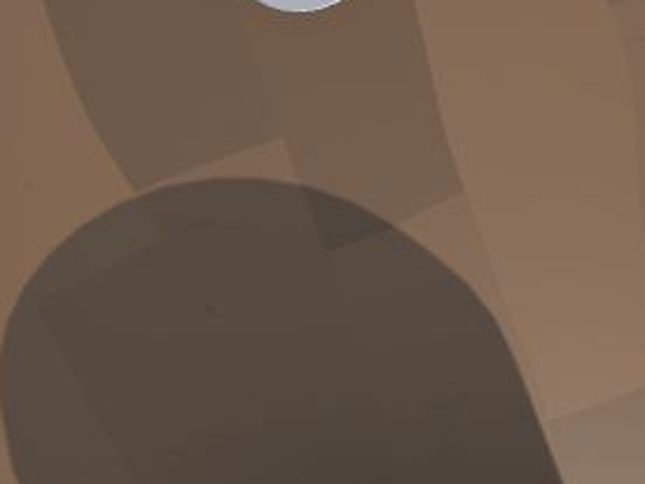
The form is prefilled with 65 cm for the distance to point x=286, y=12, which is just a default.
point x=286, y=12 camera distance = 12.3 cm
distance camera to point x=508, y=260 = 13.8 cm
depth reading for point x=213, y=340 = 14.1 cm
